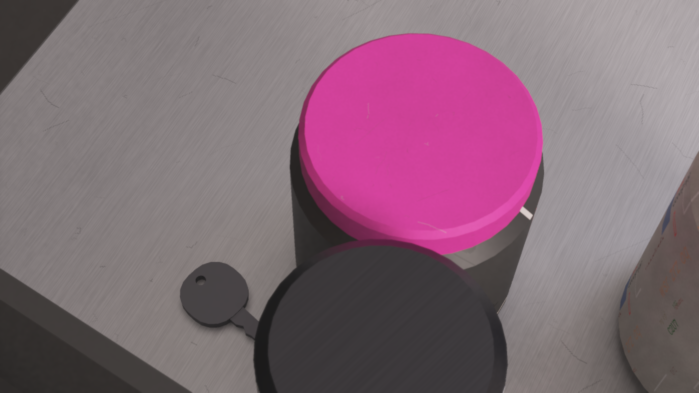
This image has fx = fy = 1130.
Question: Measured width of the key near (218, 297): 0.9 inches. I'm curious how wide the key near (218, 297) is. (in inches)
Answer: 0.9

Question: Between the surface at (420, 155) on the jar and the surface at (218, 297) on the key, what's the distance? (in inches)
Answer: 4.1

